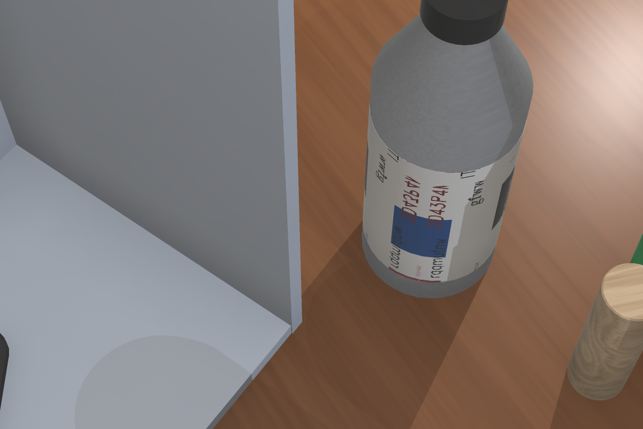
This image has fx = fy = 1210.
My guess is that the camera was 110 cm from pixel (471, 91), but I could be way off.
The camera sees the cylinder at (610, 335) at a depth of 47 cm.
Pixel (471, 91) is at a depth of 43 cm.
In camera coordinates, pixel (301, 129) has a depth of 59 cm.
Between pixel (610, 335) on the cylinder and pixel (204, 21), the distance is 20 cm.
